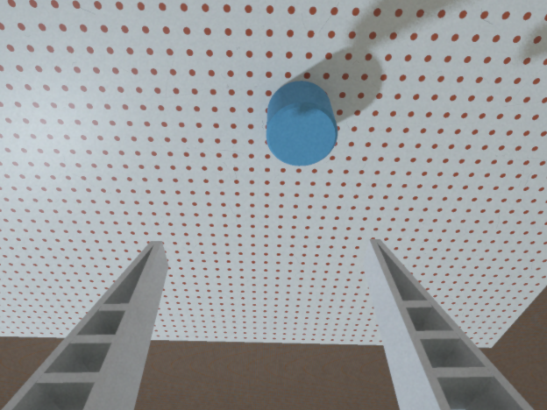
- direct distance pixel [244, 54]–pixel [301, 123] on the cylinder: 3.8 centimetres
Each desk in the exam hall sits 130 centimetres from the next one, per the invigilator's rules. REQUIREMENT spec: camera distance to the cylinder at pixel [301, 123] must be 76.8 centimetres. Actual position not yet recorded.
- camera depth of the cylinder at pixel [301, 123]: 13.3 centimetres
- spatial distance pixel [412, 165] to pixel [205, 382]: 257.2 centimetres
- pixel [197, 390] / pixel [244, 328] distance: 254.6 centimetres
